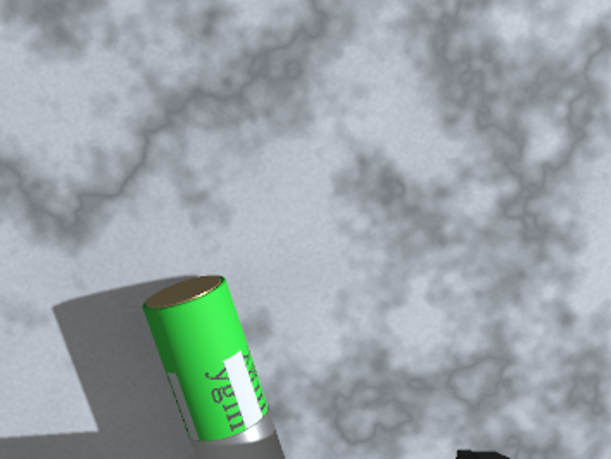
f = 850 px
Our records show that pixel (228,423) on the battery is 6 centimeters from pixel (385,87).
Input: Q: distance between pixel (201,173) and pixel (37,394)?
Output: 4.9 centimeters
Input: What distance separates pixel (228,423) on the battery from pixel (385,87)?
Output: 6 centimeters
